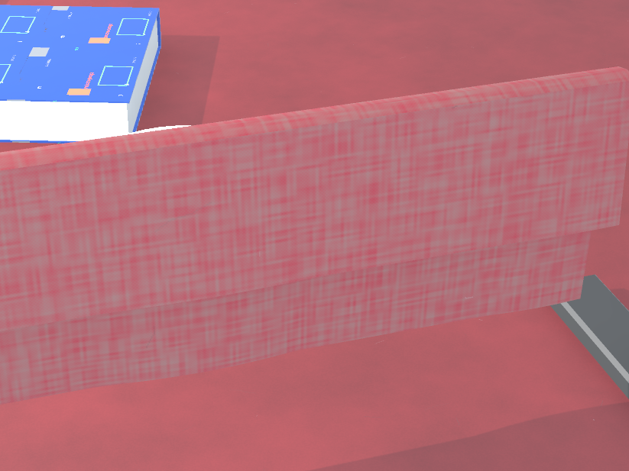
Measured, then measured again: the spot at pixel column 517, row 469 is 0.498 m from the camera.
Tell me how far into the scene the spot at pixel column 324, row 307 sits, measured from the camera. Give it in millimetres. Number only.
480
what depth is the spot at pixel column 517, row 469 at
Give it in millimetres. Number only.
498
